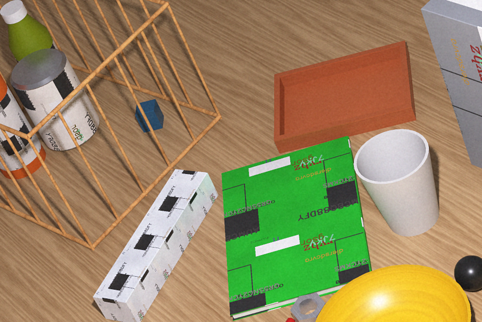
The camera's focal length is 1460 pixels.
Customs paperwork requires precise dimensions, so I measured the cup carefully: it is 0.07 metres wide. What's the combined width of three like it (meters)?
That comes to 0.21 metres.
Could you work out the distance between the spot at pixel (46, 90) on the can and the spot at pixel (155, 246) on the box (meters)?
Straight line: 0.29 metres.
